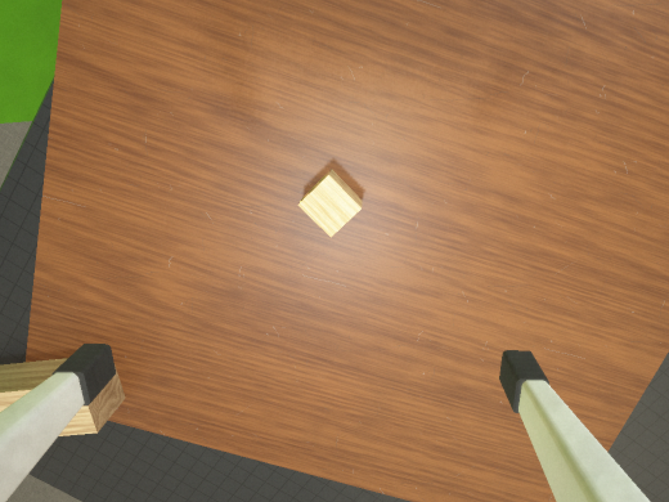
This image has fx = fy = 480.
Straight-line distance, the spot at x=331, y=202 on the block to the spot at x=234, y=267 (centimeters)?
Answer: 9cm.
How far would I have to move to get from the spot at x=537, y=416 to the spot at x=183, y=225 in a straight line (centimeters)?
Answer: 27.4cm.
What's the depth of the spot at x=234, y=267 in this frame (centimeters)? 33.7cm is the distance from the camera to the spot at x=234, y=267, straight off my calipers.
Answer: 33.7cm.
